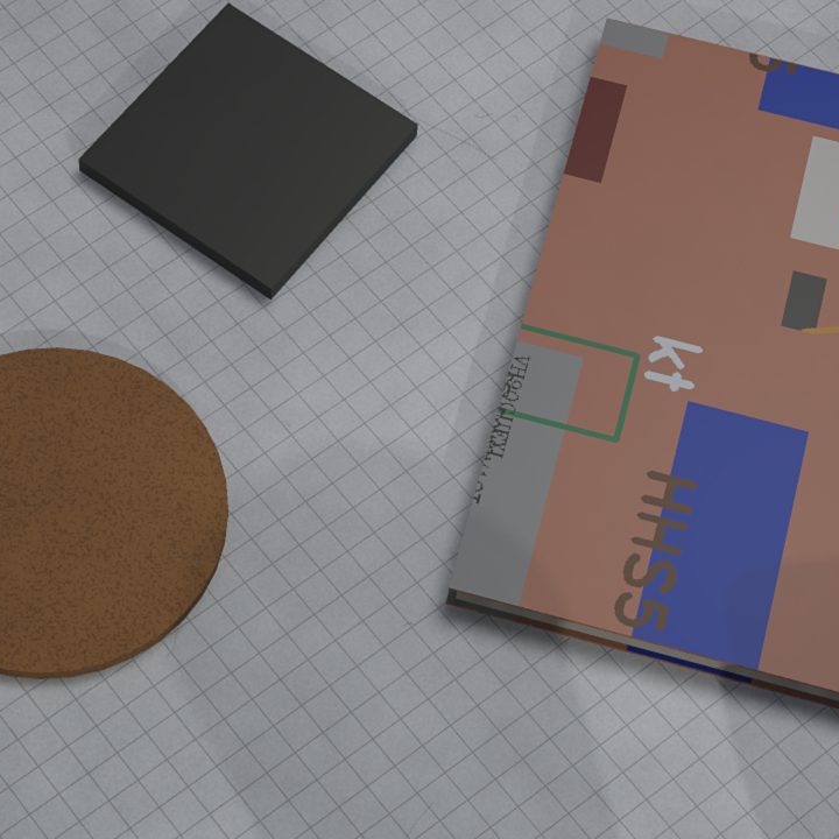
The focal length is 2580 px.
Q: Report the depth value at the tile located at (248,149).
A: 0.661 m
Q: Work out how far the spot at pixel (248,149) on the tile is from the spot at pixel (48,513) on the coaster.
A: 0.113 m
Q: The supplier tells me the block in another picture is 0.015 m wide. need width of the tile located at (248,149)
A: 0.063 m
